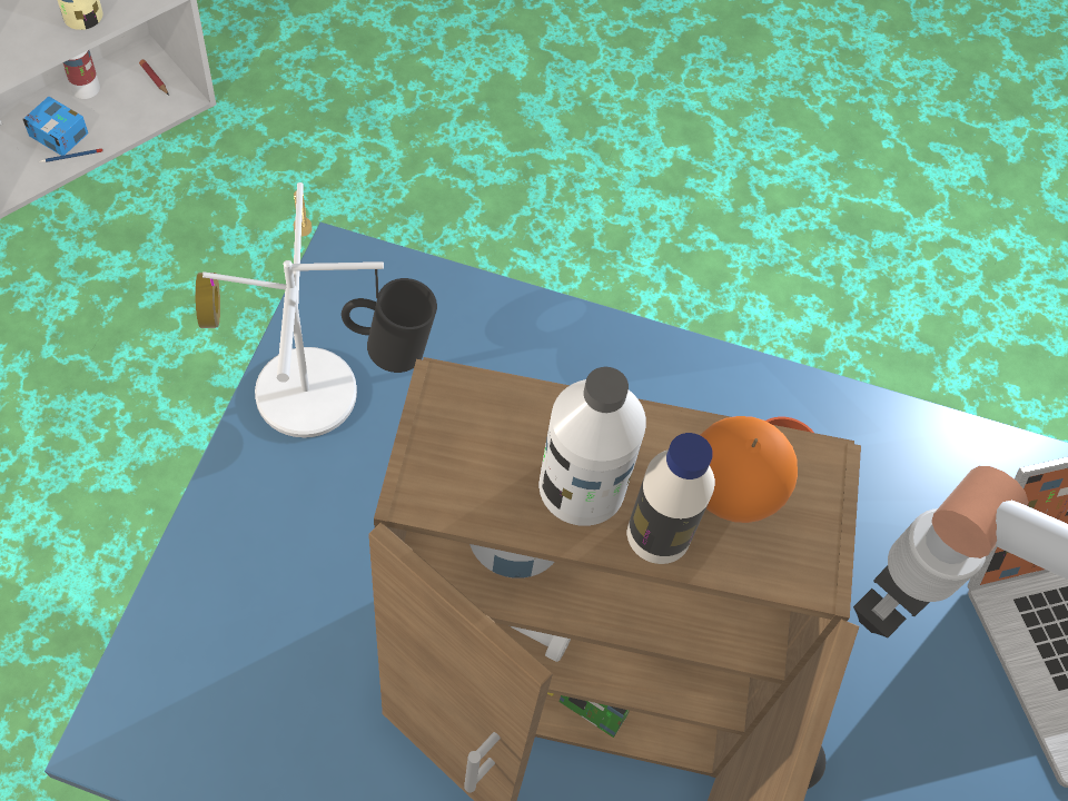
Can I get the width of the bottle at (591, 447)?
6.4 centimetres

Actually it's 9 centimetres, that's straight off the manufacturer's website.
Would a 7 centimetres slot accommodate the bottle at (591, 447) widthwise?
no

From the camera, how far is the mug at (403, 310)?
216.1 centimetres

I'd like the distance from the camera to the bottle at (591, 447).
130.6 centimetres

